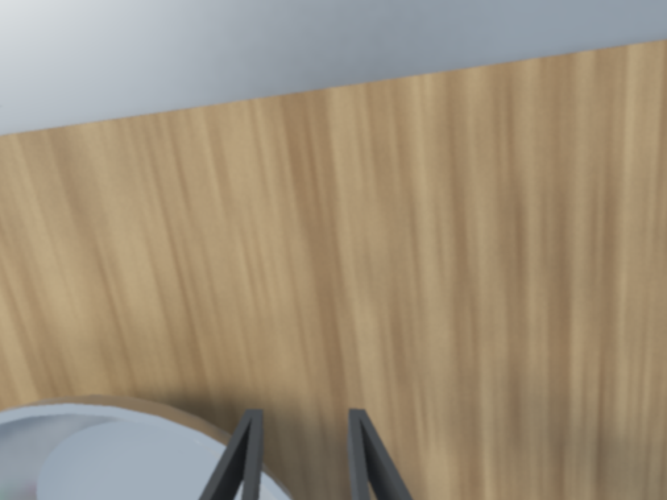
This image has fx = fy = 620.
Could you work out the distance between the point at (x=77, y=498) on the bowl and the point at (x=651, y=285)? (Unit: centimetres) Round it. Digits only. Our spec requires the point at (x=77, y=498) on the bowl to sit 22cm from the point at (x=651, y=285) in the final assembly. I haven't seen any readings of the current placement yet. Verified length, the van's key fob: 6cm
20

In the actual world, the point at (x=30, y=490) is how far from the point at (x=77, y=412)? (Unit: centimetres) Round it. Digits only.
8

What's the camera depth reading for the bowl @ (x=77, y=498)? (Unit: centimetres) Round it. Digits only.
21

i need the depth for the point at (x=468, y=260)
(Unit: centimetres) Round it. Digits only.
19

